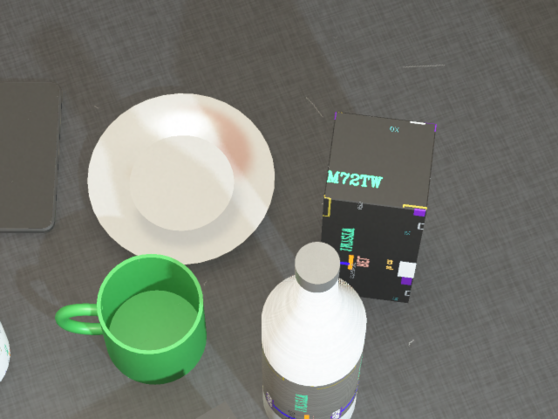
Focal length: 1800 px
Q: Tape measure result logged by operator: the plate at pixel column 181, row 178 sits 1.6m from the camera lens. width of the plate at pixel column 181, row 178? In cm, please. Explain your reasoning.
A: Depth ≈ 160.0 cm (from the question)
Opposite edges: (91, 160), (271, 194)
Apparent span = √((271 − 91)² + (194 − 160)²) = 183 px
Real span = depth × apparent span ÷ focal length = 160.0 × 183 ÷ 1800 = 16.3 cm
